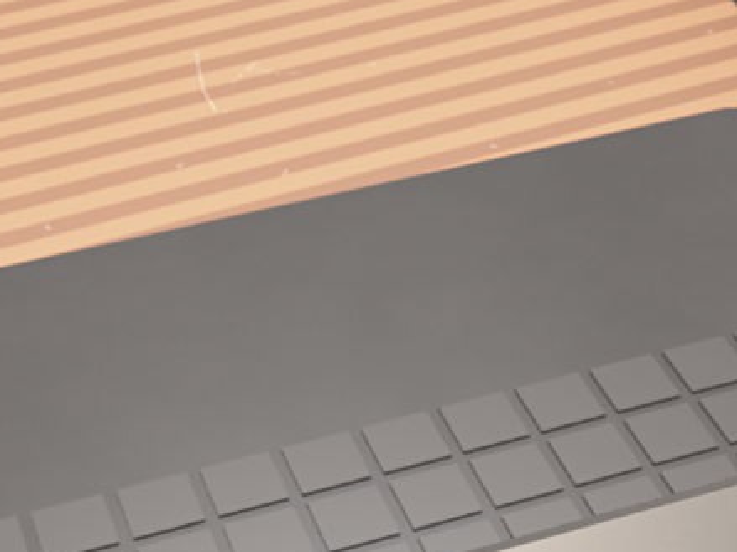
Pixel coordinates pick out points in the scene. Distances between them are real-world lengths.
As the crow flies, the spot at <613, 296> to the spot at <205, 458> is 11 centimetres.
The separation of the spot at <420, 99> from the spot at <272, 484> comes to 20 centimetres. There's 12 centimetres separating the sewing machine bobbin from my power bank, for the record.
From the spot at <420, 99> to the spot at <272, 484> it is 20 centimetres.
